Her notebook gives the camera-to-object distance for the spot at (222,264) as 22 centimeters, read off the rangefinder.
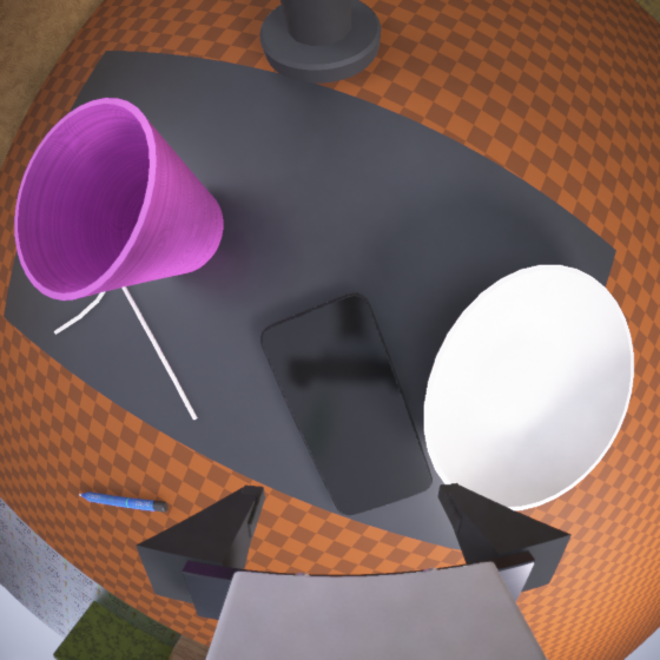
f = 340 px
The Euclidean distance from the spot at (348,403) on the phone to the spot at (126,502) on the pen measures 22.6 centimeters.
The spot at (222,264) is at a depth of 22 centimeters.
